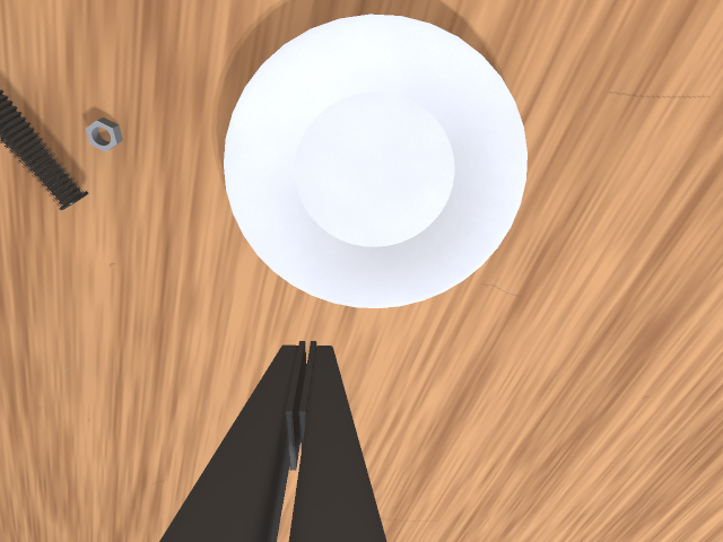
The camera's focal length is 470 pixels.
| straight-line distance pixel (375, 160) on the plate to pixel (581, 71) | 100 millimeters |
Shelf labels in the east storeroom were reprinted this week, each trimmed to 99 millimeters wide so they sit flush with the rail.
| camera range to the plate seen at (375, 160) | 229 millimeters |
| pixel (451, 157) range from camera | 228 millimeters |
